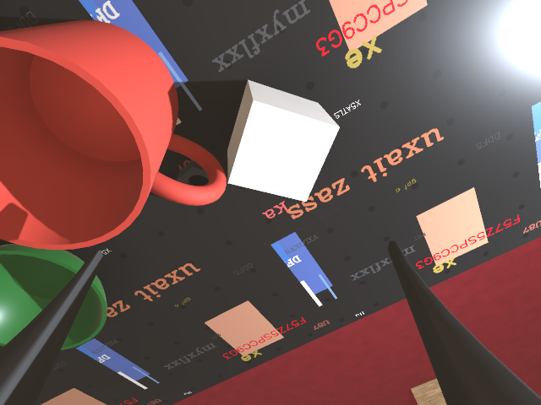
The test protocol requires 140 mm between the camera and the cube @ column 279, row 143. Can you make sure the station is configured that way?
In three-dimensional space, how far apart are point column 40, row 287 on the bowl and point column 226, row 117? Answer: I get 212 mm.
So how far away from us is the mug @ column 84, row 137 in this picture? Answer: The mug @ column 84, row 137 sits about 210 mm away.
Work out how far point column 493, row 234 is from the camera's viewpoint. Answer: Maybe 304 mm.
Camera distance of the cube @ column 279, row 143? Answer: Depth: 179 mm.
